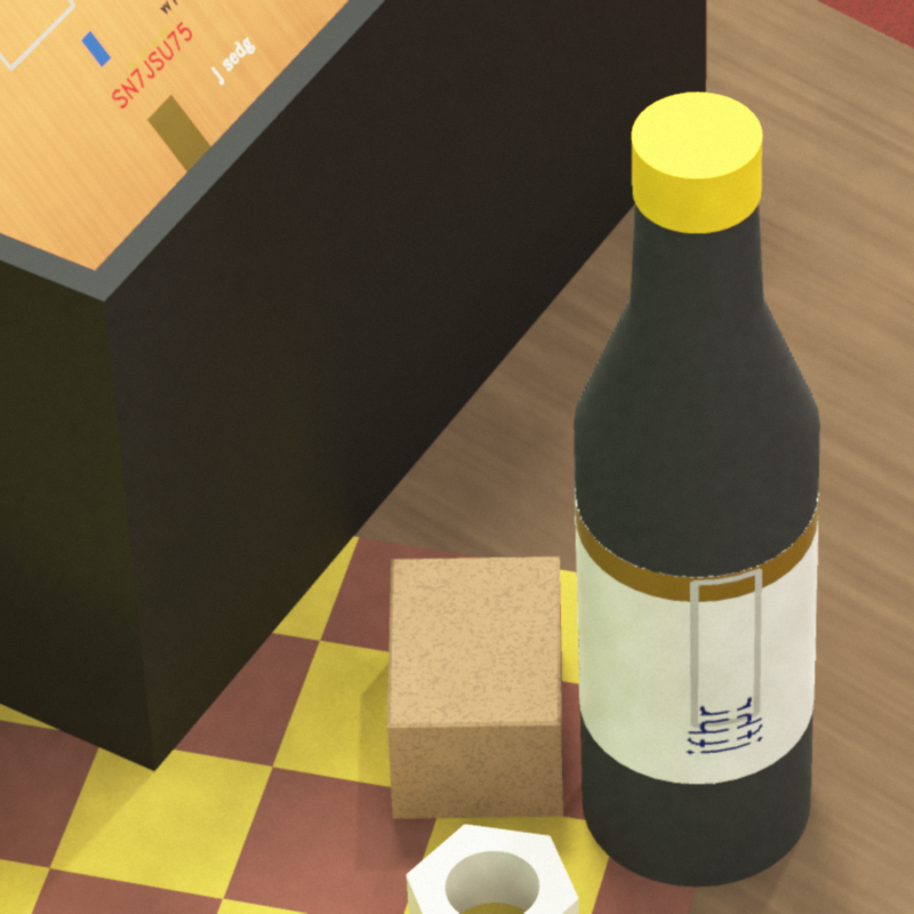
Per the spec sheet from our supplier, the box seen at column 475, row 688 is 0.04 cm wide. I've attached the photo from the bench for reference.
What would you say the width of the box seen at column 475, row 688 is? I think there's been a mix-up: it looks like 0.04 m, not 0.04 cm.
